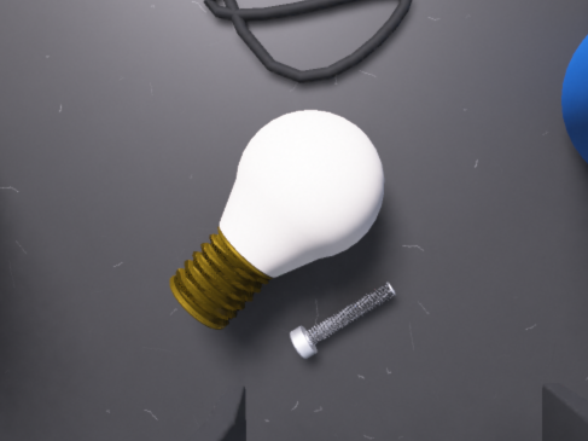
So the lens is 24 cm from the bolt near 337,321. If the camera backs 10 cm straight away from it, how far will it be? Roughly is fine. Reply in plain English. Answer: Going by the figure you gave, it's 34 cm.
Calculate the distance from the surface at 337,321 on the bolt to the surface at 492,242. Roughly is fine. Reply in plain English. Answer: The Euclidean distance from the surface at 337,321 on the bolt to the surface at 492,242 measures 8 cm.
